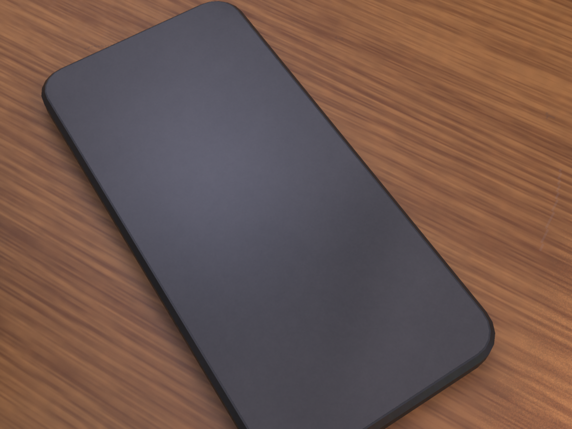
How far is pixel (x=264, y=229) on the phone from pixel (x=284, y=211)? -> ~0.8 cm
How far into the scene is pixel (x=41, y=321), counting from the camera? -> ~22.4 cm
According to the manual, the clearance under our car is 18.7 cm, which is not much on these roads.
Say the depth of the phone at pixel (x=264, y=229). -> ~22.9 cm
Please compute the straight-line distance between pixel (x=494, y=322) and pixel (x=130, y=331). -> ~10.2 cm
